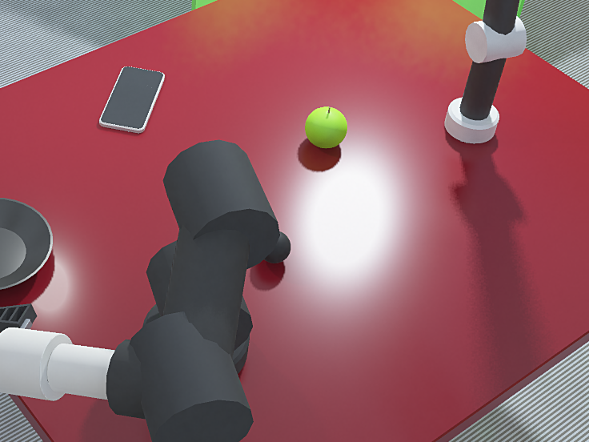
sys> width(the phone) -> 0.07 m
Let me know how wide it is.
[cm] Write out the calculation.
True span = 7.0 cm, as given
There's nothing to calculate: the width is 7.0 cm.
